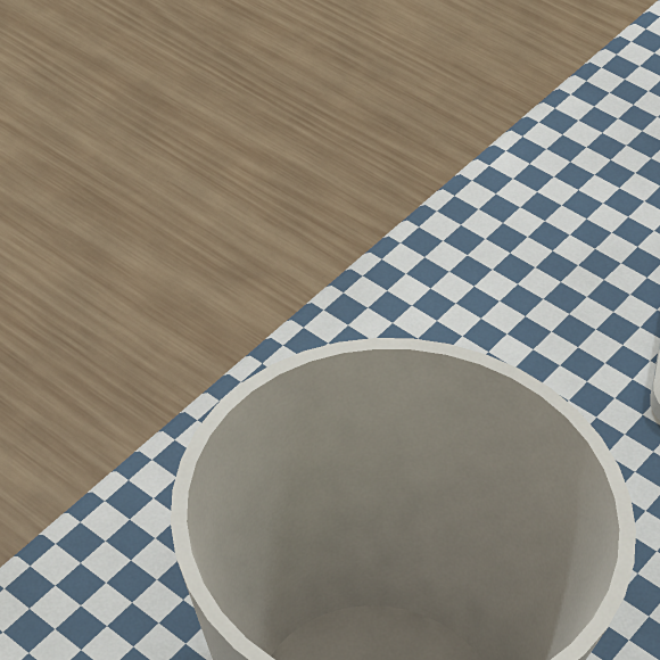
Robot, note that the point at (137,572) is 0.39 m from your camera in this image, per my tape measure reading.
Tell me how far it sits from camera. 0.39 m, as you mentioned.
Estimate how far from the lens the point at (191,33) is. The depth is 1.862 m.
